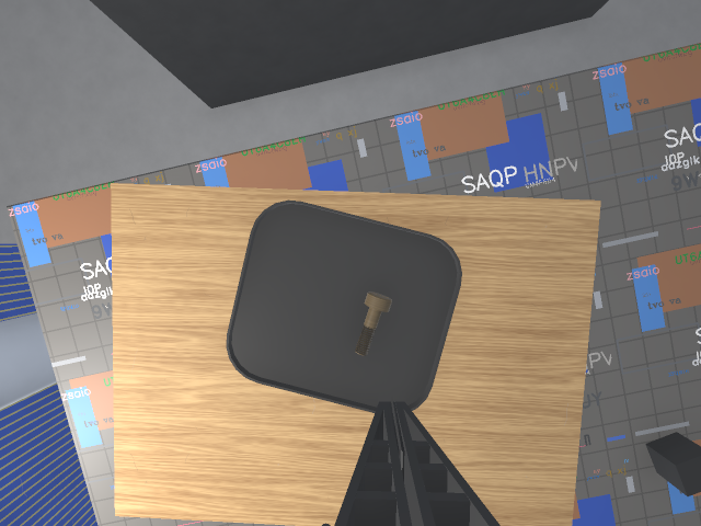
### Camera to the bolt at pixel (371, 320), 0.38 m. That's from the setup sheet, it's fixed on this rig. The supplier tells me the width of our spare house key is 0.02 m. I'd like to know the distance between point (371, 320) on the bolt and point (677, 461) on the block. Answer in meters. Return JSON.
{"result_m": 0.37}

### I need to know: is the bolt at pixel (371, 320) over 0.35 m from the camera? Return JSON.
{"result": true}

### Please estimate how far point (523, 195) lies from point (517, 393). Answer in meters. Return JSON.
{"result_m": 0.24}

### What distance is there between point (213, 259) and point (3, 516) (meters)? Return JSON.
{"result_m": 0.63}

